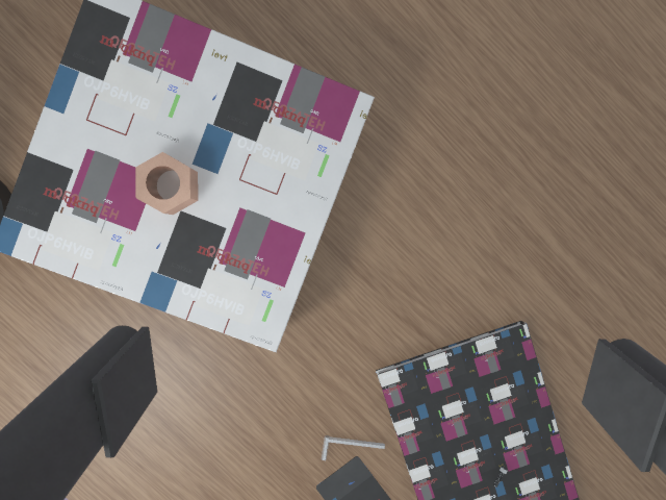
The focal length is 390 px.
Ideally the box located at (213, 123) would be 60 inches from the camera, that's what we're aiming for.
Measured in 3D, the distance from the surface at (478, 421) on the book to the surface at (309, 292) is 8 inches.
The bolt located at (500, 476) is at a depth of 16 inches.
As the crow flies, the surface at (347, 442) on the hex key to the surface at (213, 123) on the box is 13 inches.
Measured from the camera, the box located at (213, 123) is 12 inches away.
